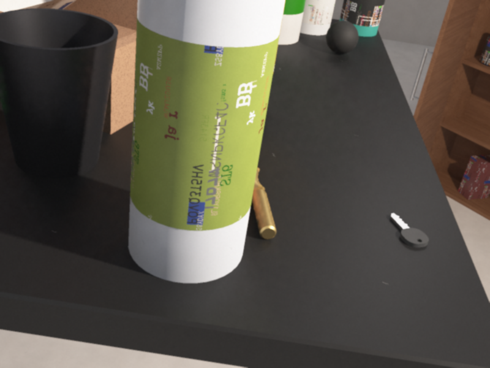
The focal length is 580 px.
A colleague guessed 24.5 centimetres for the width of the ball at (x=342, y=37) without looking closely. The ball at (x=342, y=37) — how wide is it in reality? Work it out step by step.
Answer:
Distance ≈ 76.3 cm
Endpoints: (326, 37), (358, 37)
Size in pixels = 358 - 326 = 32 px
Real size = distance · size in pixels / focal length = 76.3 · 32 / 580 = 4.2 cm
